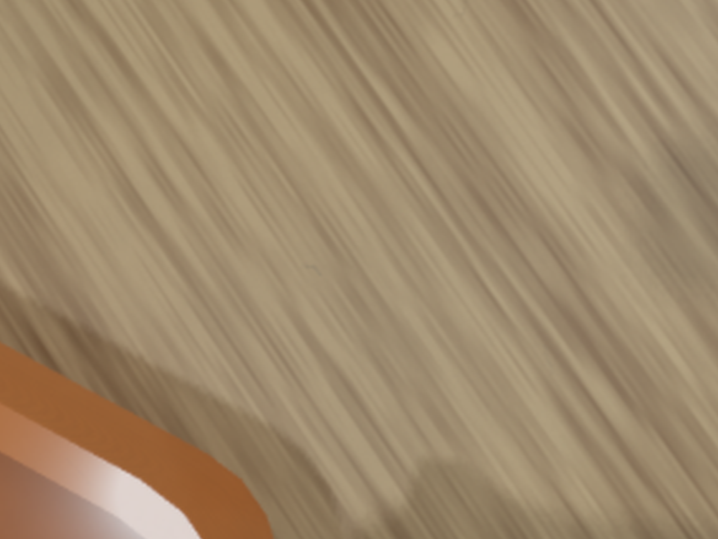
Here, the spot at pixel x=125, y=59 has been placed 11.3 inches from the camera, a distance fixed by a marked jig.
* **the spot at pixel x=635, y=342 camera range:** 10.4 inches
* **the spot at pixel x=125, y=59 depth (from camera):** 11.3 inches
